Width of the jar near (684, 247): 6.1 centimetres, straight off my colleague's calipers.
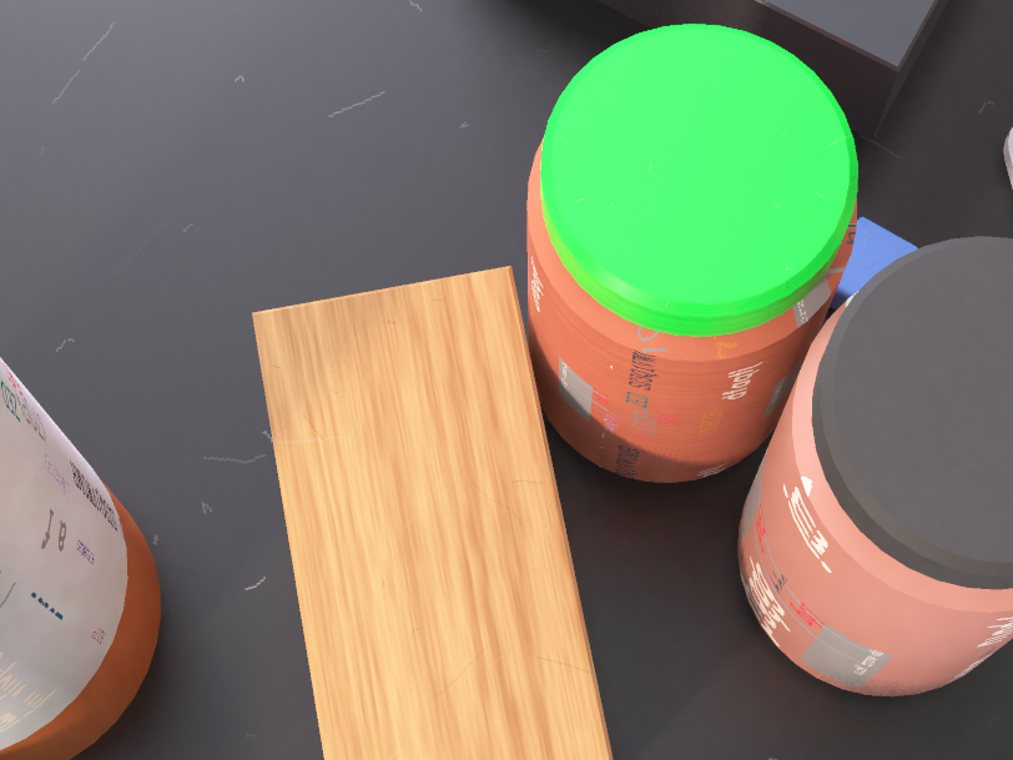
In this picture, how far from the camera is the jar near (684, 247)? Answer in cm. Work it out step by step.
Physical size = 6.1 cm (from the question)
Edge pixels: (528, 253), (850, 253)
Apparent size = 850 − 528 = 322 px
Focal length ≈ 1980 px
Depth = focal length × physical size ÷ apparent size = 1980 × 6.1 ÷ 322 = 37.5 cm
